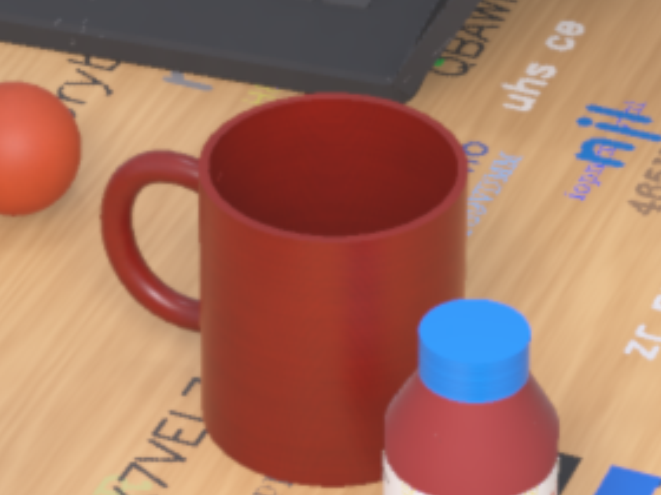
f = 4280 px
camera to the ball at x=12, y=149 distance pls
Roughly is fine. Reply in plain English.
Relative to the camera, the ball at x=12, y=149 sits at a depth of 134 cm.
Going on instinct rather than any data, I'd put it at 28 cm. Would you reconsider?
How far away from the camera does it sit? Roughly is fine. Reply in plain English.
The camera is separated from the ball at x=12, y=149 by 134 cm.
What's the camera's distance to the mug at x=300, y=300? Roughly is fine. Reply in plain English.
Relative to the camera, the mug at x=300, y=300 sits at a depth of 122 cm.
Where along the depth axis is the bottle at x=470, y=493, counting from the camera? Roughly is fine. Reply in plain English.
The camera sees the bottle at x=470, y=493 at a depth of 115 cm.
